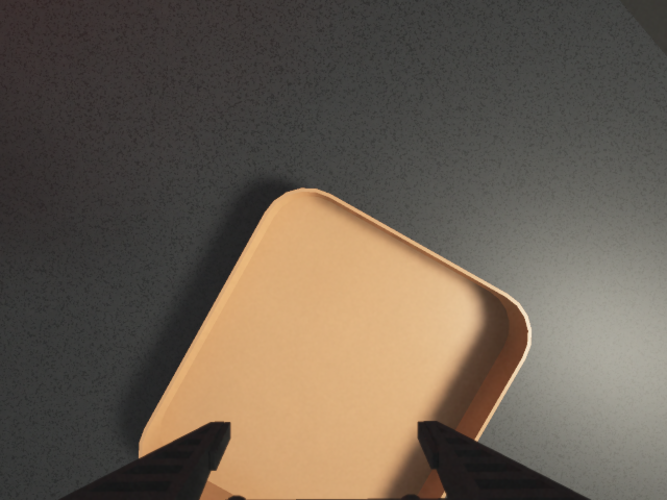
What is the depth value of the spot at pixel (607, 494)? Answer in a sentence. The distance from the camera to the spot at pixel (607, 494) is 352mm.
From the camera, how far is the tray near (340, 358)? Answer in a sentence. The depth of the tray near (340, 358) is 346mm.
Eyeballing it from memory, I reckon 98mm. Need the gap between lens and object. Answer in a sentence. Seen from the camera, the tray near (340, 358) lies at a depth of 346mm.
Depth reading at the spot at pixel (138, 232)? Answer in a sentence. The distance between the lens and the spot at pixel (138, 232) is 346mm.
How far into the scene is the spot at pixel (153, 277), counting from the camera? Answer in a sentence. The spot at pixel (153, 277) is at a depth of 347mm.
